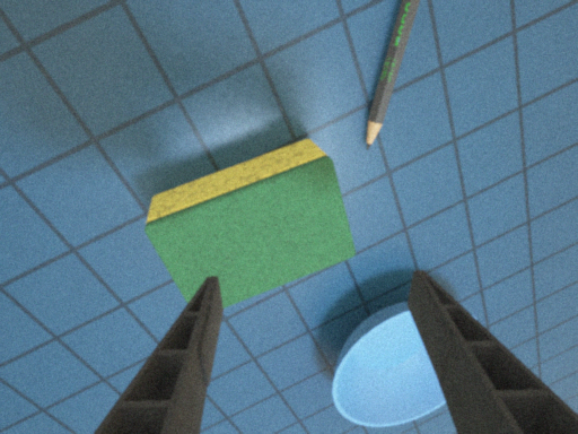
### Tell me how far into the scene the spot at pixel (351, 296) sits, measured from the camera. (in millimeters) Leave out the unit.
281

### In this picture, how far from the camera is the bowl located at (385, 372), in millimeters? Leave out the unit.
322

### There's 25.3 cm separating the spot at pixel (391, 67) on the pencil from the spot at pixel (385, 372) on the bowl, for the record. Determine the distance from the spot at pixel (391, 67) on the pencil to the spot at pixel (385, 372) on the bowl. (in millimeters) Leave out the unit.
253

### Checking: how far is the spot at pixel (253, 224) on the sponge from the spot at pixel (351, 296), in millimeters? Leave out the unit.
128

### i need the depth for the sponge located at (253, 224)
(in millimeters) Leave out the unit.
188

